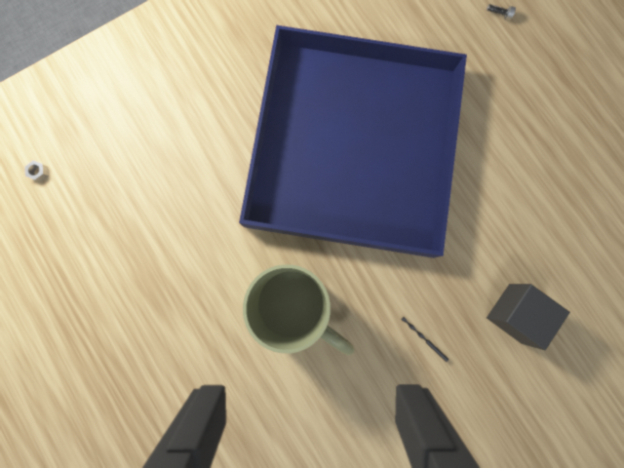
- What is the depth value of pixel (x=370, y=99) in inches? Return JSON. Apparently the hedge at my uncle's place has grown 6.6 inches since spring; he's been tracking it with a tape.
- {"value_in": 17.7}
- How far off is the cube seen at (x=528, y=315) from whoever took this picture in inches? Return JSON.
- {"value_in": 14.9}
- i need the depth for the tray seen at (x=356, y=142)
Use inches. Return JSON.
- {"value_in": 17.4}
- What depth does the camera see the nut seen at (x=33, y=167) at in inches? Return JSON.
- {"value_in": 17.1}
